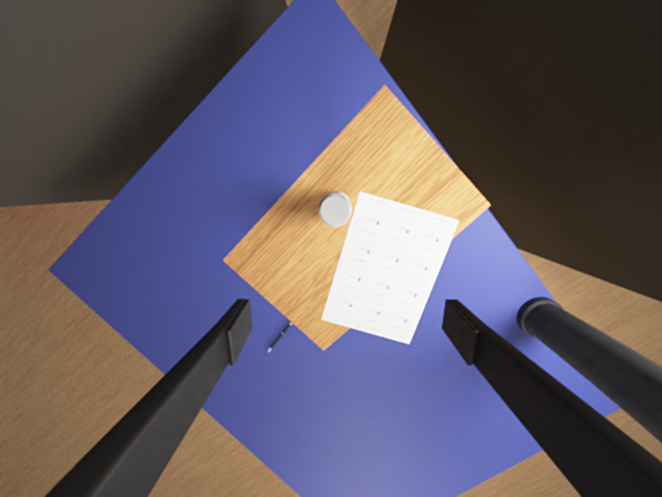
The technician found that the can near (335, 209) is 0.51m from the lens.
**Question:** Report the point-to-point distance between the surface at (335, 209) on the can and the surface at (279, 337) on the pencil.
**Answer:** Straight line: 0.439m.

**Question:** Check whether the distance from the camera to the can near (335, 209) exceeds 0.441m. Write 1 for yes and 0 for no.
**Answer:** 1

